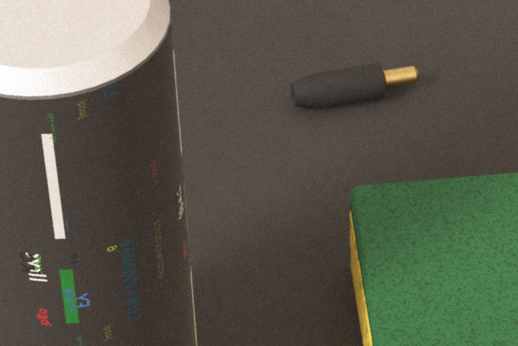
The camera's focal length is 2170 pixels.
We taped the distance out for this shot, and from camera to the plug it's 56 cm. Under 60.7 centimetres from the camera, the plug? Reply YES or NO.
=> YES
